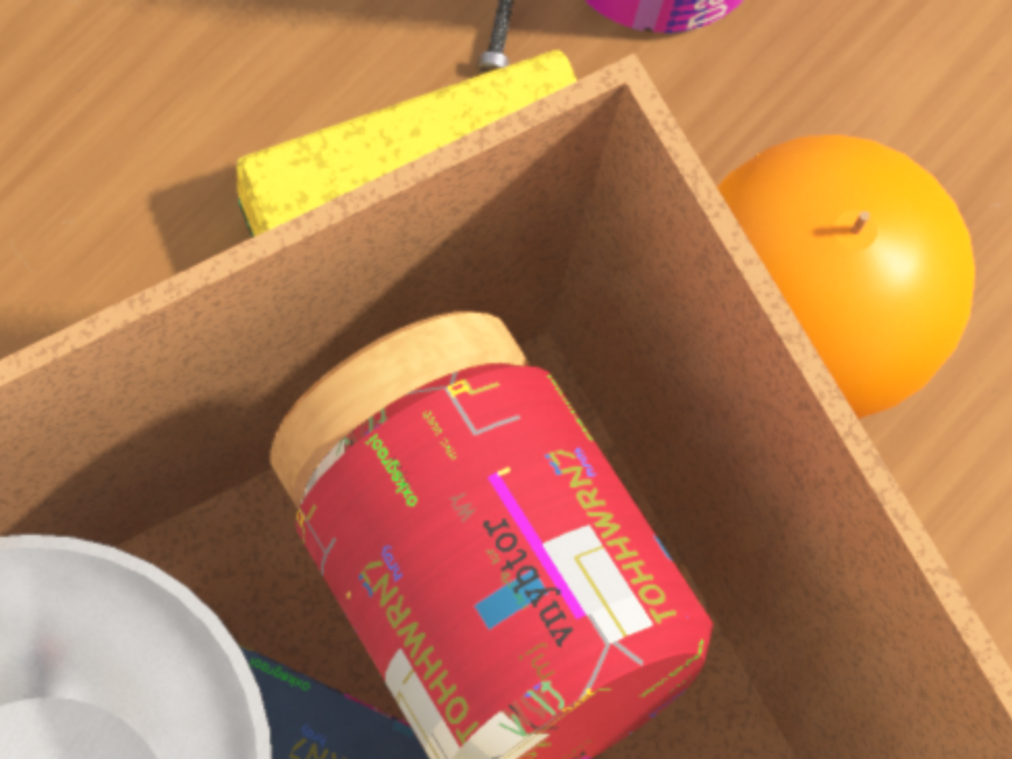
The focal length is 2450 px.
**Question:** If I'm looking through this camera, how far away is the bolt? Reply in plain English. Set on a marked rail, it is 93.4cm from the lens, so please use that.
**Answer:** It's 93.4cm away.

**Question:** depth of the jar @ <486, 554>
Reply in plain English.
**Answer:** The depth is 68.3cm.

